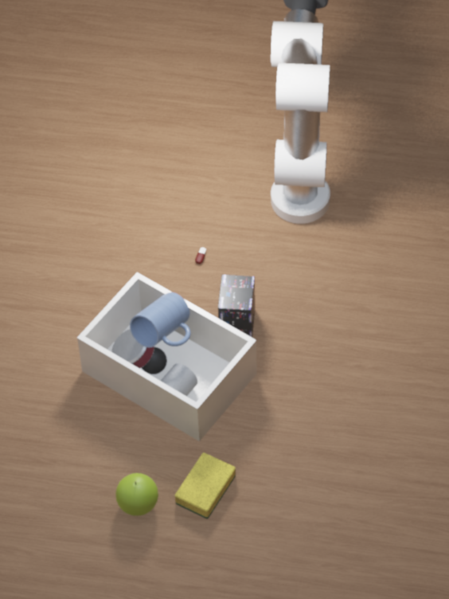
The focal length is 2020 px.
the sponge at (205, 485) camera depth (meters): 3.96
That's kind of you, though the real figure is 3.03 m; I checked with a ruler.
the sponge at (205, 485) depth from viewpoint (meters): 3.03
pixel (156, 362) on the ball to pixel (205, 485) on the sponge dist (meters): 0.23
